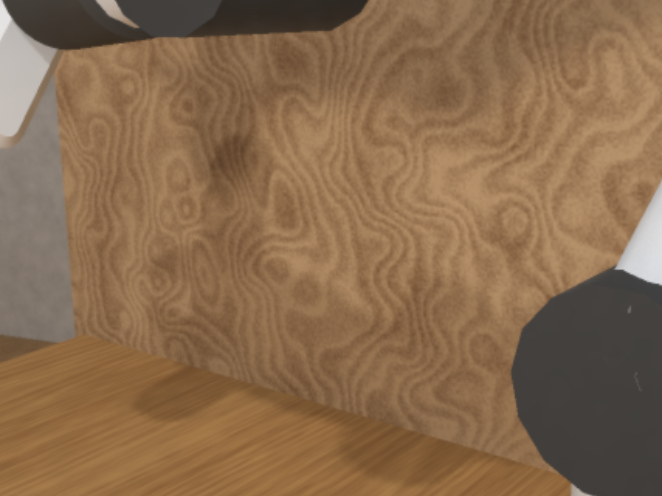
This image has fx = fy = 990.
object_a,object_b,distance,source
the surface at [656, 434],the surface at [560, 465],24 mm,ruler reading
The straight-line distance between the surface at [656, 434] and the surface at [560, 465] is 24 mm.
